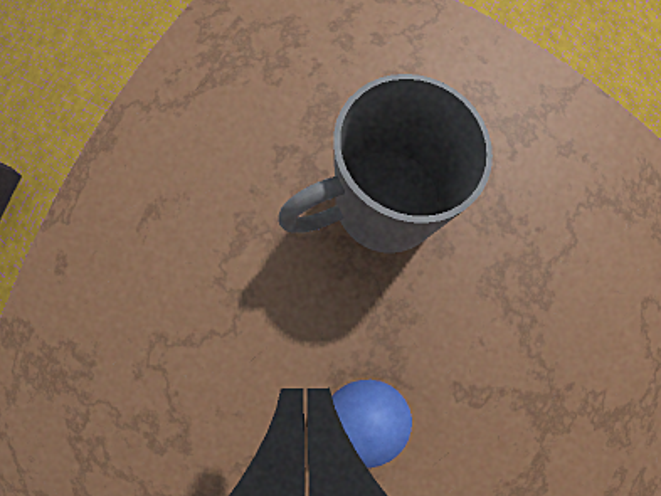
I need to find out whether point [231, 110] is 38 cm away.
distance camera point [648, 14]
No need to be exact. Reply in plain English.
Approximately 122 cm.
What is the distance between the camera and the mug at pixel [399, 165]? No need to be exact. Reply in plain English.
Depth: 28 cm.
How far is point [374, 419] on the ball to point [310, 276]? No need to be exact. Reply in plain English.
Around 11 cm.
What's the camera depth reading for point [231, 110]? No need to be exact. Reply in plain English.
29 cm.
